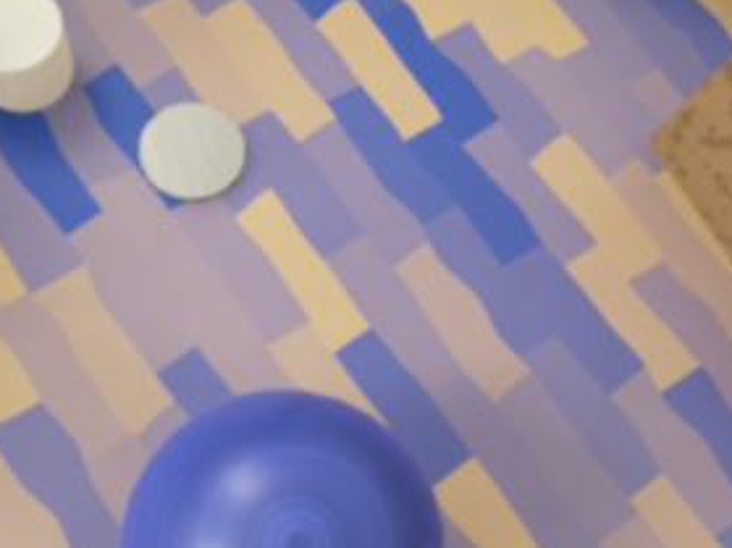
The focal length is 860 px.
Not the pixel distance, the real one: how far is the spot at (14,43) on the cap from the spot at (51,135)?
2.1 centimetres
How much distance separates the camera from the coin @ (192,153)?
19.8 centimetres
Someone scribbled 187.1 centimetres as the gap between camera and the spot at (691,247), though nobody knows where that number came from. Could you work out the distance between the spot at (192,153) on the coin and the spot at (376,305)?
5.4 centimetres
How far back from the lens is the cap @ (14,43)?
18.3 centimetres
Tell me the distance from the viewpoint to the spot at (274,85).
20.9 centimetres
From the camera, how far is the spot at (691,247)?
21.3 centimetres
